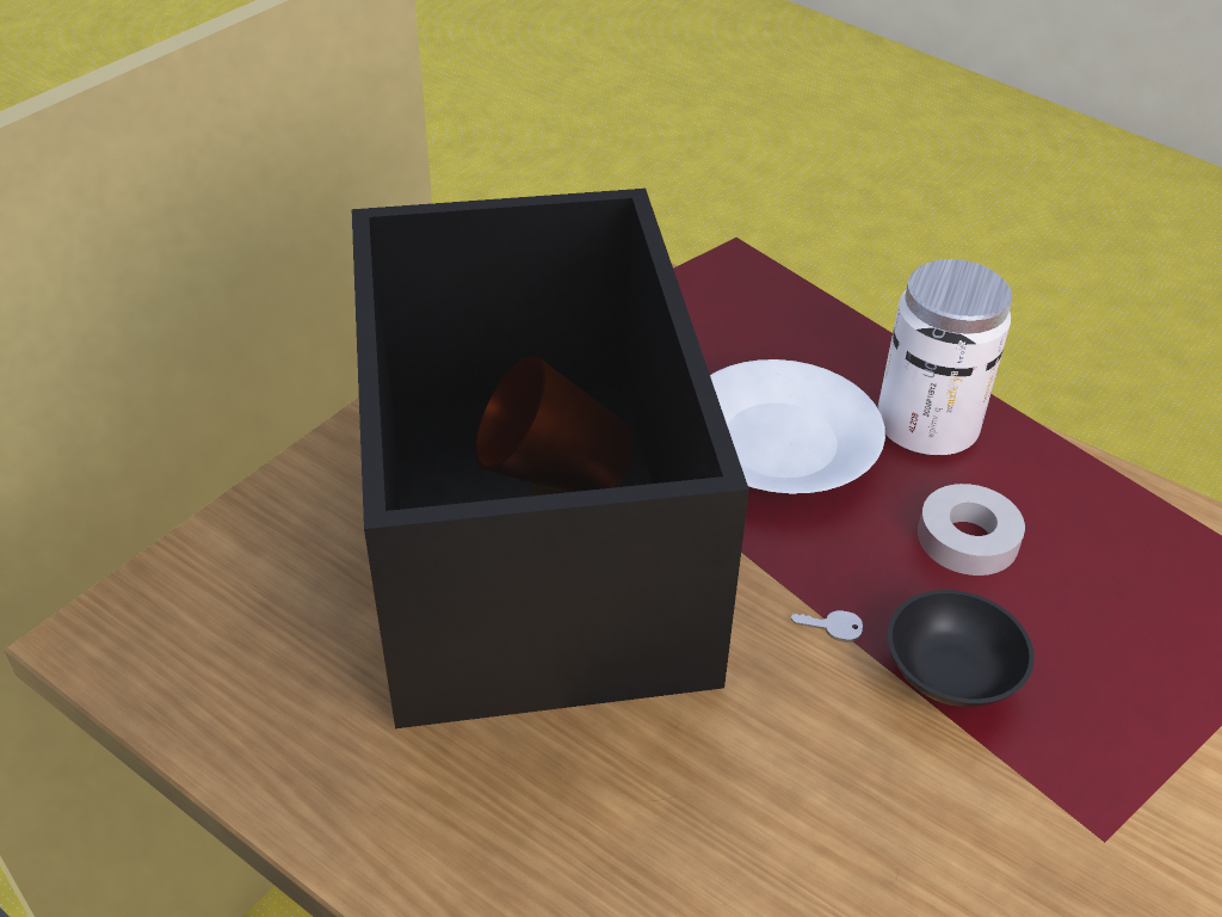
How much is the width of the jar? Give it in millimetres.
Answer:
The span of the jar from edge to edge is 74 mm.
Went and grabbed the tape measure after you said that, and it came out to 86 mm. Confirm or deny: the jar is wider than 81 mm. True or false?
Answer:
true
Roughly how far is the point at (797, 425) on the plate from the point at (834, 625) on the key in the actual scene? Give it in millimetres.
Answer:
The straight-line distance between the point at (797, 425) on the plate and the point at (834, 625) on the key is 222 mm.
